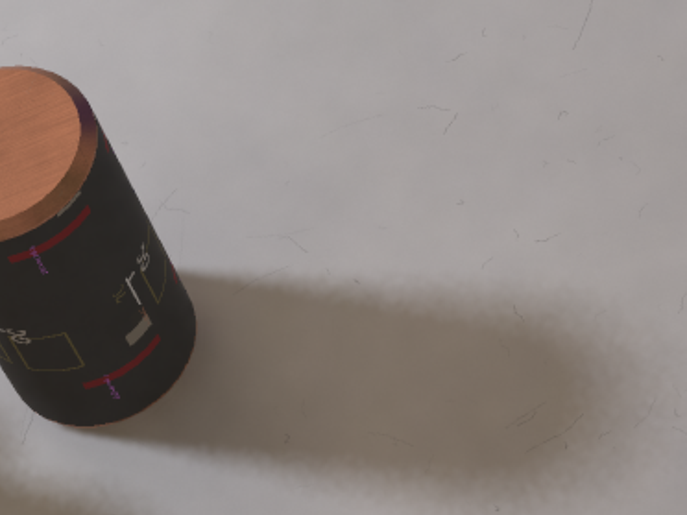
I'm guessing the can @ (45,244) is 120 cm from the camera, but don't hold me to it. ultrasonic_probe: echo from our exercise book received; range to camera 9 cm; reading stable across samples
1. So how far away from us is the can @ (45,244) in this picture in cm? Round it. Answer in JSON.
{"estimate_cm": 104}
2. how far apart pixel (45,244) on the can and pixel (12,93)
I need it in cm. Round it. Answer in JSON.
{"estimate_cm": 5}
